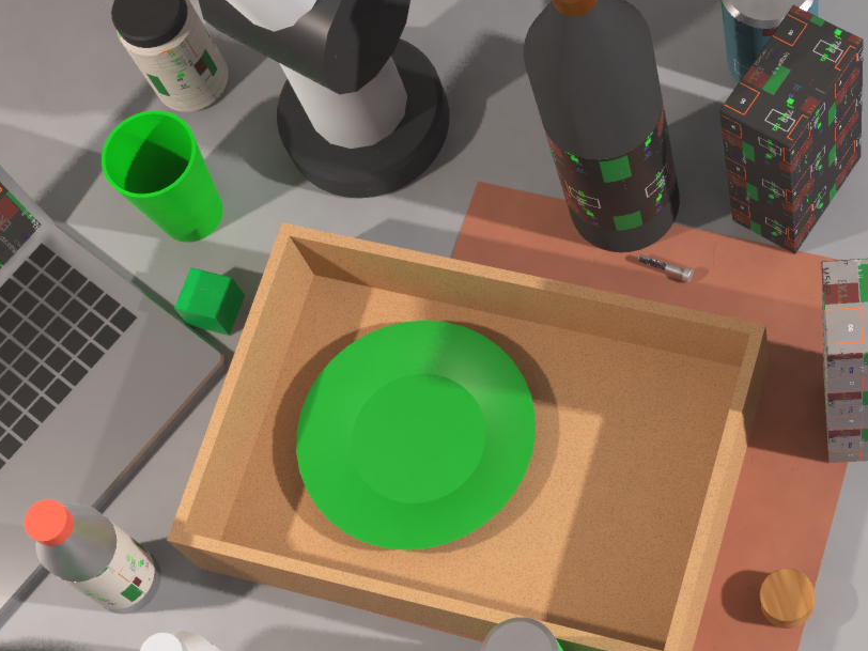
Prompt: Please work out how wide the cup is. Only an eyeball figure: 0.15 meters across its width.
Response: 0.11 meters.

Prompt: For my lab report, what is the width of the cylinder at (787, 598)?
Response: 0.04 meters.

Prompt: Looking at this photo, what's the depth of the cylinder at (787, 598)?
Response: 1.34 meters.

